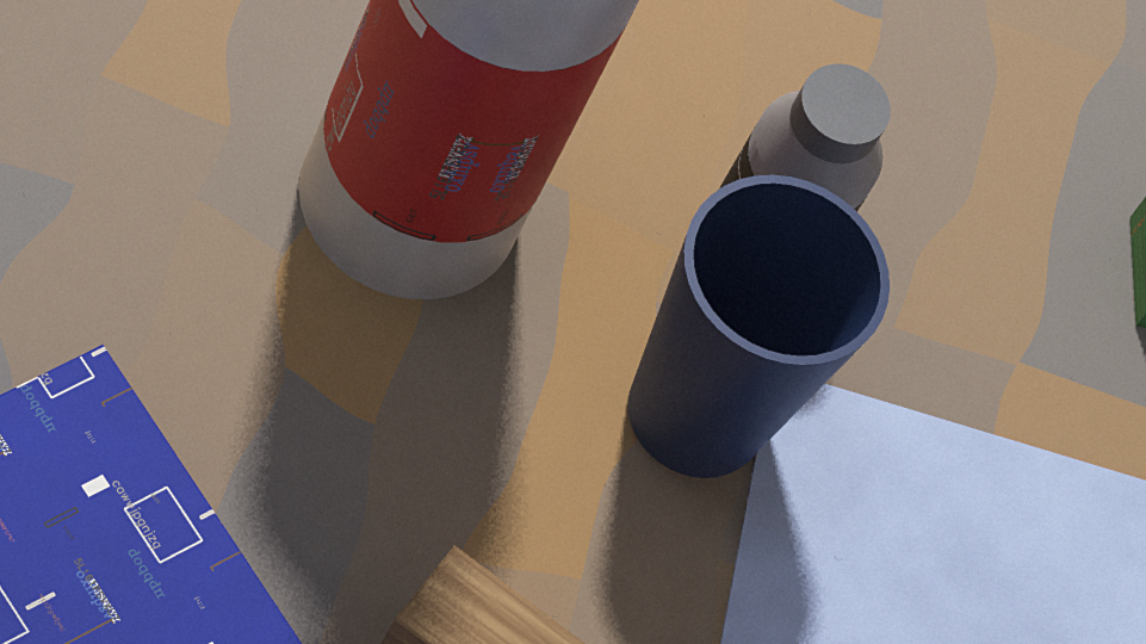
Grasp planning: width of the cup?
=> 0.06 m.
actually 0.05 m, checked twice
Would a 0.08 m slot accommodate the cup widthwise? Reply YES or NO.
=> YES.
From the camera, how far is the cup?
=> 1.17 m.
